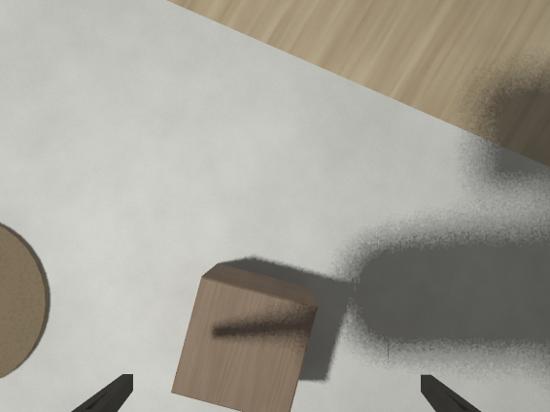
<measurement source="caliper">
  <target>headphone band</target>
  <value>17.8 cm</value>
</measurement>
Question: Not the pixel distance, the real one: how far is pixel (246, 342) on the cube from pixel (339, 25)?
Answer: 17.4 cm

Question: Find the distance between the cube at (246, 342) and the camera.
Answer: 19.5 cm

